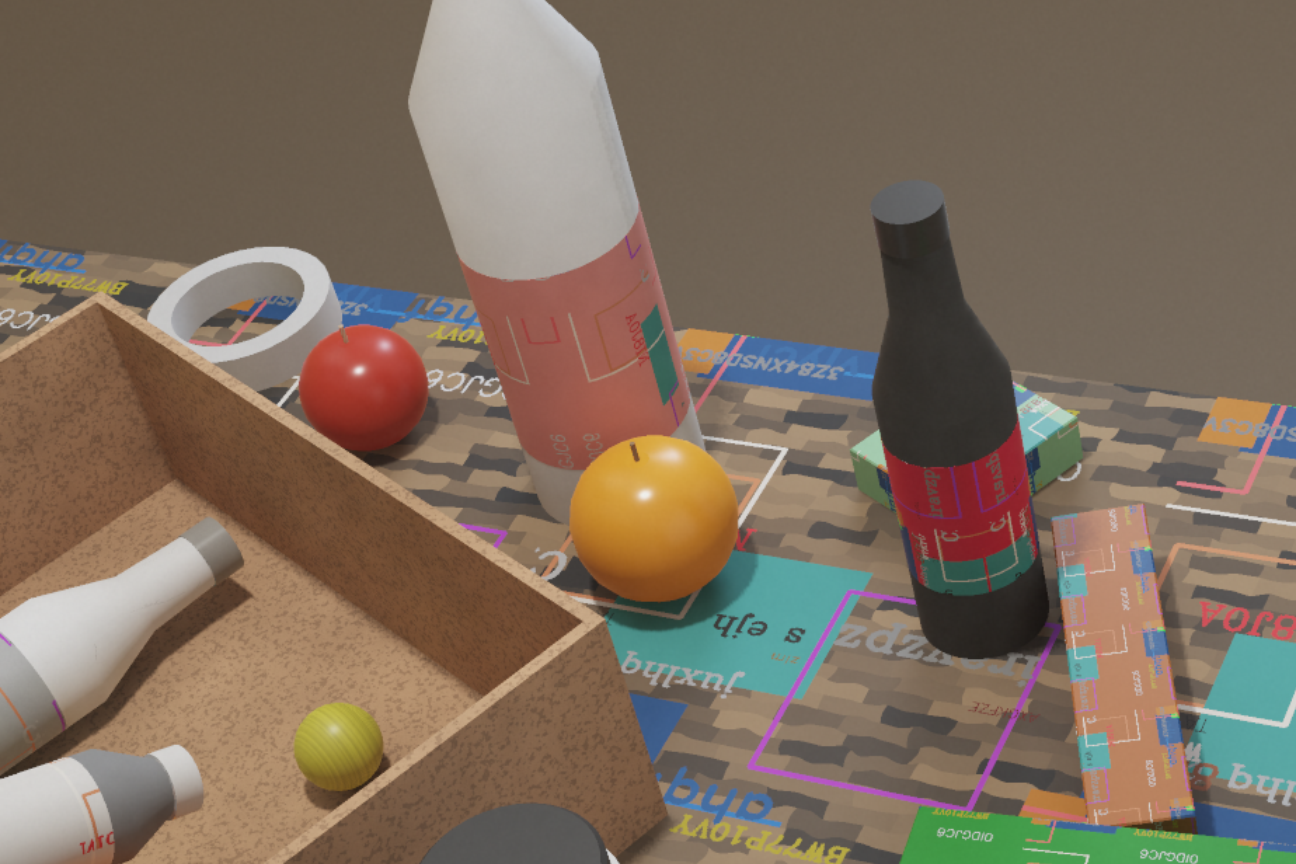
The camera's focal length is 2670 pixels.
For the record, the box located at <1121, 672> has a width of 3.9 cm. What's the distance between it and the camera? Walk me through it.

Physical size = 3.9 cm, as given
Edges: (1070, 683), (1170, 668)
Size in pixels = √((1170 - 1070)² + (683 - 668)²) = 101 px
Distance from the camera = focal length × physical size / size in pixels = 2670 × 3.9 / 101 = 103.1 cm
